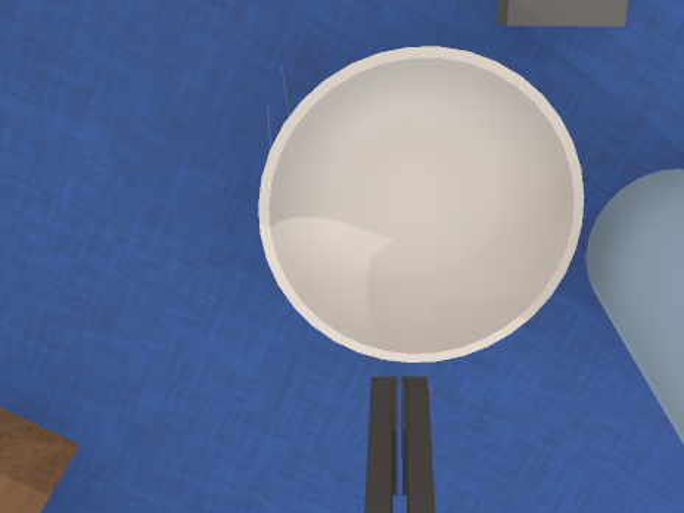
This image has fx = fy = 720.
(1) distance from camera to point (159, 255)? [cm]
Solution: around 24 centimeters
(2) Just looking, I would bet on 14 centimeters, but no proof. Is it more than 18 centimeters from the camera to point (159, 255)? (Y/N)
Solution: Y
